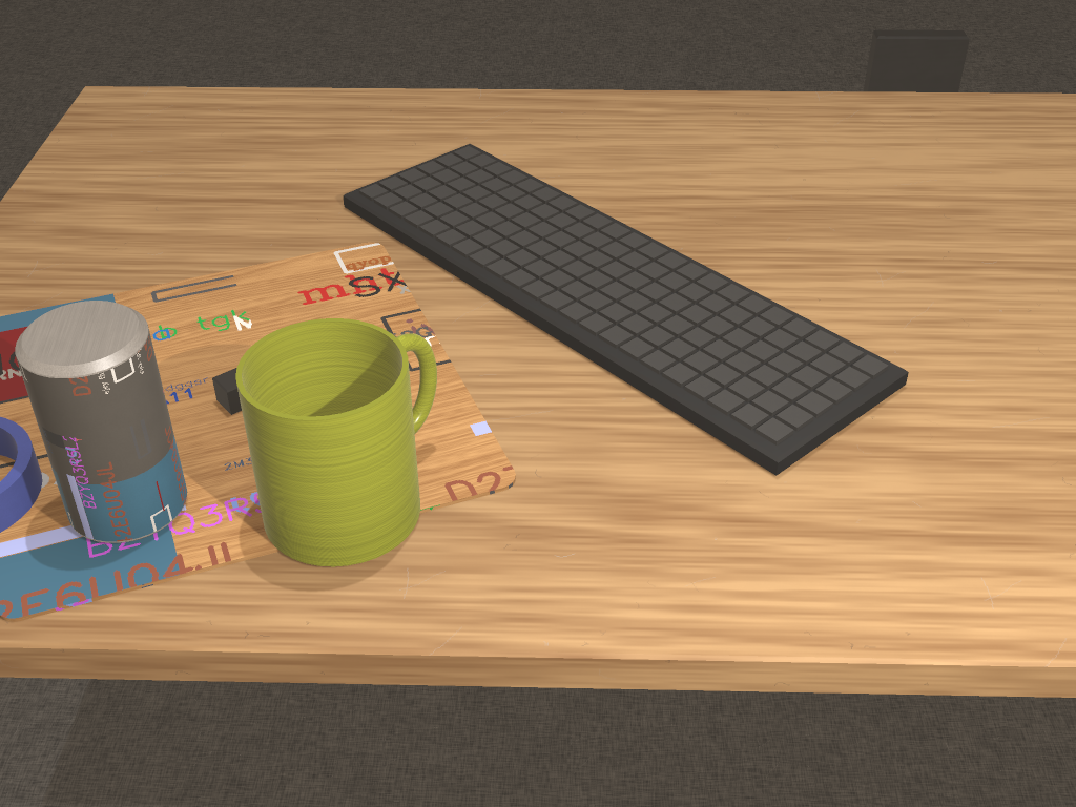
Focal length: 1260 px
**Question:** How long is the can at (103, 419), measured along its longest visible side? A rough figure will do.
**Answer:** Roughly 0.13 m.

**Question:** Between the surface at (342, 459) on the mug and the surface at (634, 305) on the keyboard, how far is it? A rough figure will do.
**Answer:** It's about 0.29 m.

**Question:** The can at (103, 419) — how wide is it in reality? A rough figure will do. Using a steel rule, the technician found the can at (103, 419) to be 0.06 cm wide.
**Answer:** 0.06 cm can't be right. It looks like about 0.06 m.

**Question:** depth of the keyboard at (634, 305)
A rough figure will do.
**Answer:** 0.85 m, roughly.

